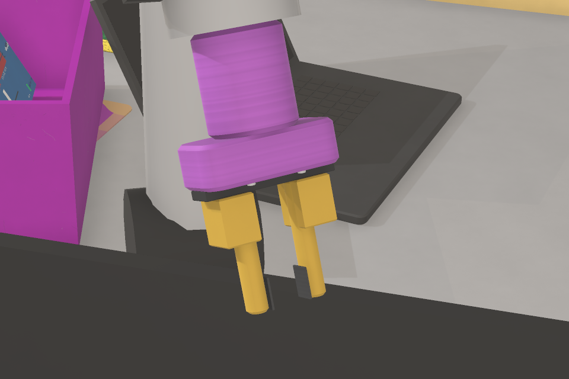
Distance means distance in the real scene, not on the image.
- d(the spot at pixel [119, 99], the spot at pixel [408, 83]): 38 cm.
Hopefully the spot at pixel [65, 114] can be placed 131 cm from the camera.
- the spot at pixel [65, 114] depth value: 133 cm.
